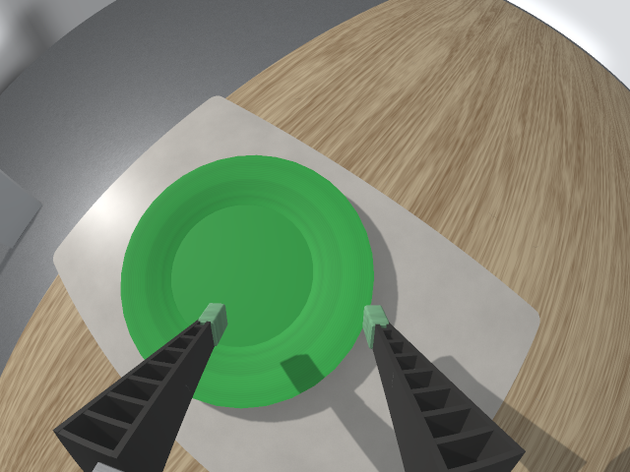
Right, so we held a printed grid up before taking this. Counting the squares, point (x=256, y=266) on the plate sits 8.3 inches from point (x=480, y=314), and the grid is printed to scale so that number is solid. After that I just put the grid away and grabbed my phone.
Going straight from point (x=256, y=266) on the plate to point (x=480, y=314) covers 8.3 inches.
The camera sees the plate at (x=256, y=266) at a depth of 9.8 inches.
